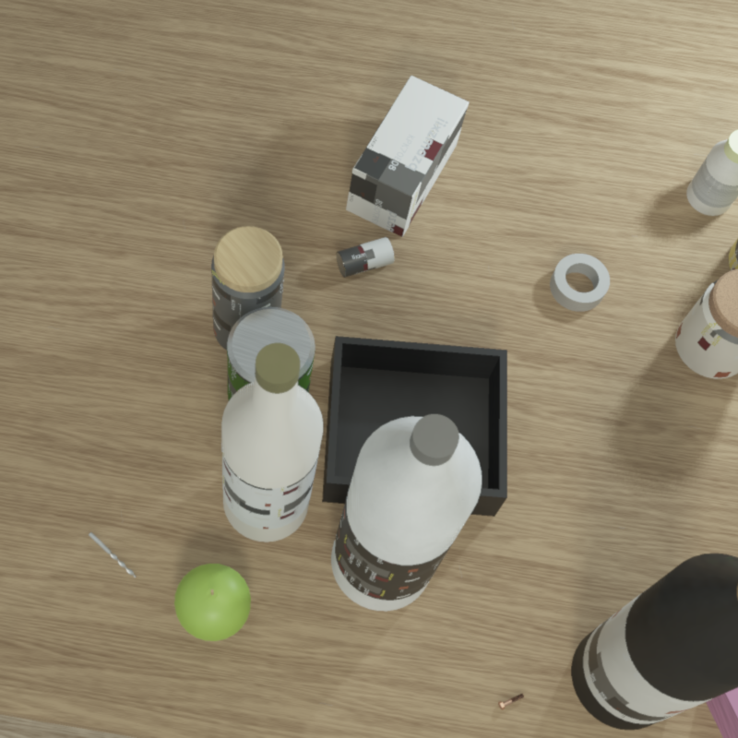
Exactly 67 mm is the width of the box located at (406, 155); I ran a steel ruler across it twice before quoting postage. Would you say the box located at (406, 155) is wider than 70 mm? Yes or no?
No.
